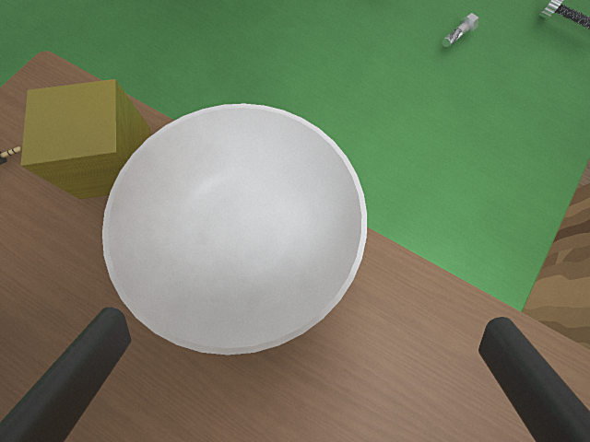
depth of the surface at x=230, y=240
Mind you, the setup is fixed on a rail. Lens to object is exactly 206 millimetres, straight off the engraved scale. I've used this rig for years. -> 206 millimetres
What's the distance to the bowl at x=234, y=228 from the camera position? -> ~209 millimetres
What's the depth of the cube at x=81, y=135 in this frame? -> ~175 millimetres
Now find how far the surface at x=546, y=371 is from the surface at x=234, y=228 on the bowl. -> ~171 millimetres
